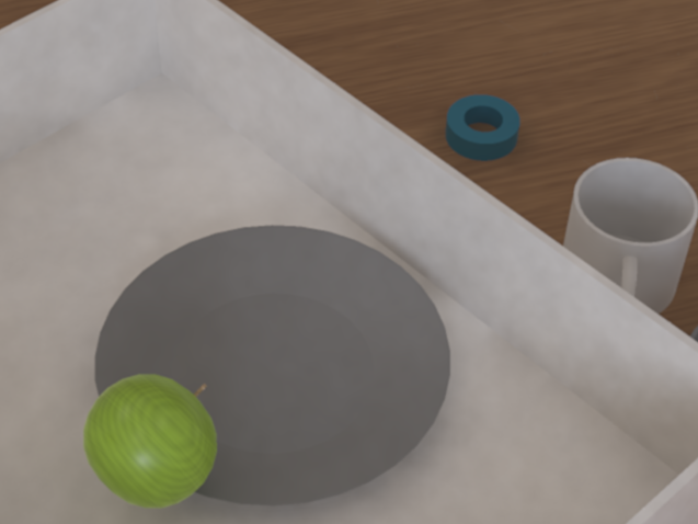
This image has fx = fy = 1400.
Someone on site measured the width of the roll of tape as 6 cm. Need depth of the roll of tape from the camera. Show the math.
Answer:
Actual size = 6.0 cm (as stated)
Endpoints: (446, 122), (517, 132)
Size in the image = sqrt((517 - 446)^2 + (132 - 122)^2) = 72 px
Depth = focal length * actual size / size in the image = 1400 * 6.0 / 72 = 116.7 cm
